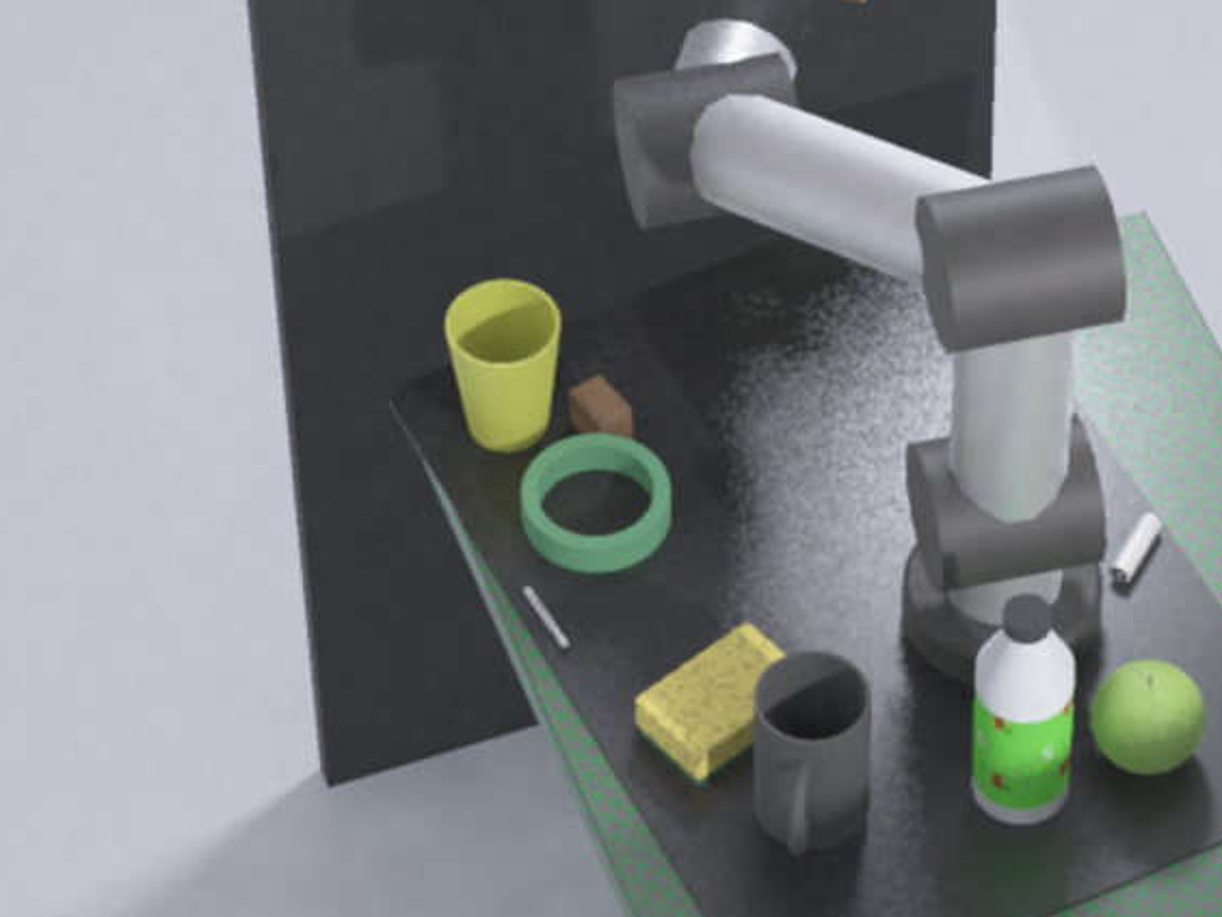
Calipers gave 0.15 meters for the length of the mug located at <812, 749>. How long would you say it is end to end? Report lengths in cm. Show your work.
True size: about 15.0 cm (as stated)
No estimate is needed, so the answer is 15.0 cm.
